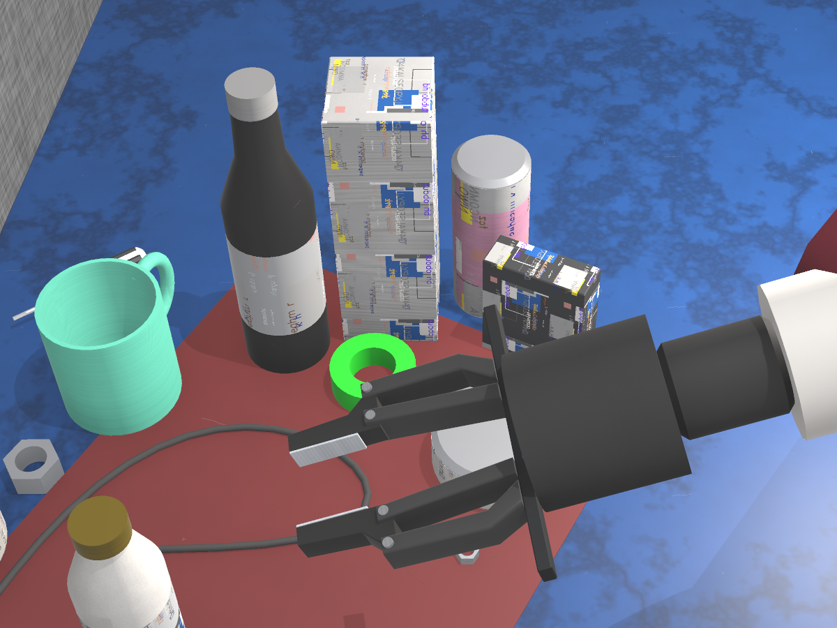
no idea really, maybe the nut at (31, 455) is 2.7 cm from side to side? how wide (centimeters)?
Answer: 3.2 cm.
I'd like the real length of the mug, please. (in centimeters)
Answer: 11.9 cm.
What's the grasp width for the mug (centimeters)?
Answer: 8 cm.
